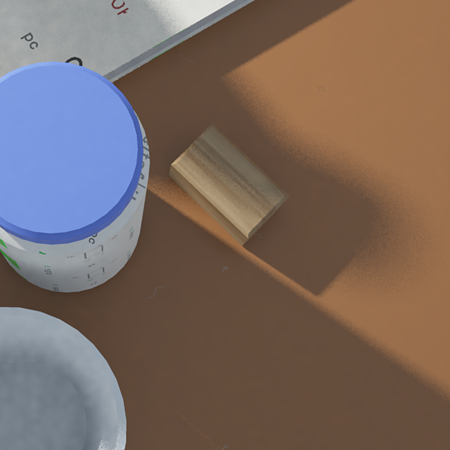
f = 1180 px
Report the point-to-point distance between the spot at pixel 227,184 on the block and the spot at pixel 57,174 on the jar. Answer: about 14.4 cm
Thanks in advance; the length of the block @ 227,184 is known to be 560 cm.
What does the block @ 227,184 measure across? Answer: about 3.2 cm
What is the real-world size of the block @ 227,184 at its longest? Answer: 560 cm can't be right. It looks like about 4.8 cm.
